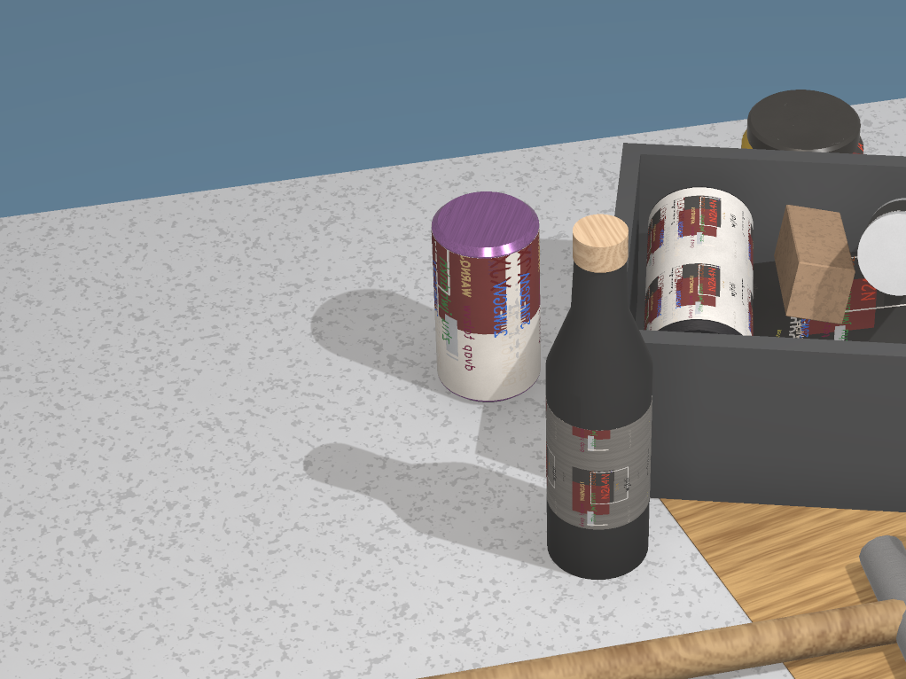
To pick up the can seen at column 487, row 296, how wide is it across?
0.2 feet
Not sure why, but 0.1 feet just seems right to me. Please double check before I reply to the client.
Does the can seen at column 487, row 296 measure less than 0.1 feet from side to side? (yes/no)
no
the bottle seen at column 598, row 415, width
0.2 feet
